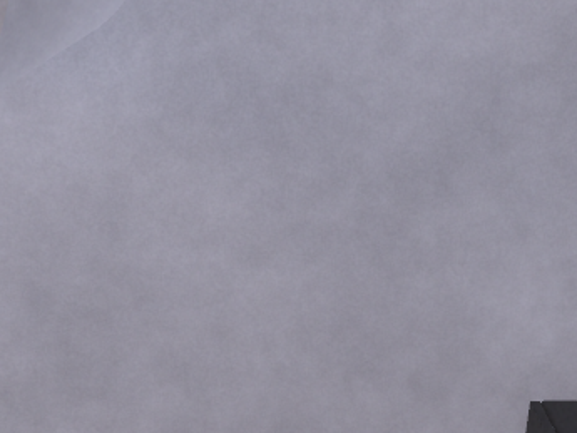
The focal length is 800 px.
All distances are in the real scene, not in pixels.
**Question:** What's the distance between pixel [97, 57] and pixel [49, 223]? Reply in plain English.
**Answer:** Estimated: 48 mm.

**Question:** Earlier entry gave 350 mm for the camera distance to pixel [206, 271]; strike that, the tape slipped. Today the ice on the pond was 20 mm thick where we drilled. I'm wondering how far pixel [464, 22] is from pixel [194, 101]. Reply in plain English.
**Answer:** Around 72 mm.

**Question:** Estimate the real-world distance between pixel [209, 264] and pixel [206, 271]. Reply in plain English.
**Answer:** That's roughly 2 mm.

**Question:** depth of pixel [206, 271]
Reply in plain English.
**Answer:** Roughly 226 mm.

